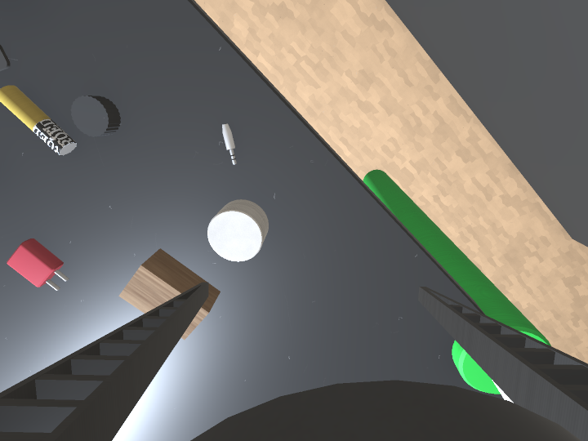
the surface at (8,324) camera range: 37.4 cm
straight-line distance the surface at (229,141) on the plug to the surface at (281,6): 83.6 cm
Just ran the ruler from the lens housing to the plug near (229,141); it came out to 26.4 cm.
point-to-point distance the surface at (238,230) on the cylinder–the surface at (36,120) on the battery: 20.1 cm
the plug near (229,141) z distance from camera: 26.4 cm
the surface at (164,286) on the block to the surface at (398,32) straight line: 95.8 cm
